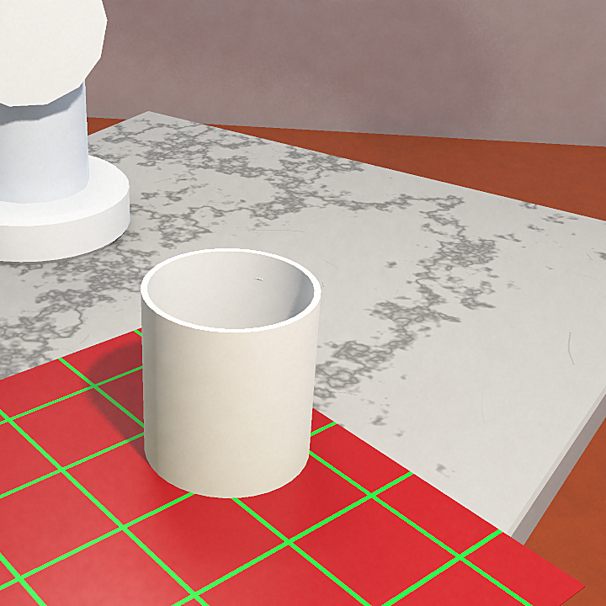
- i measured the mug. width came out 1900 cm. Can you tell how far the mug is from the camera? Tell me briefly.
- Roughly 45.9 cm from the viewpoint.
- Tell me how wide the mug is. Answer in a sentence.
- 1900 cm can't be right. It looks like about 8.1 cm.
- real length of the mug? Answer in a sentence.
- I make the mug about 12.5 cm.
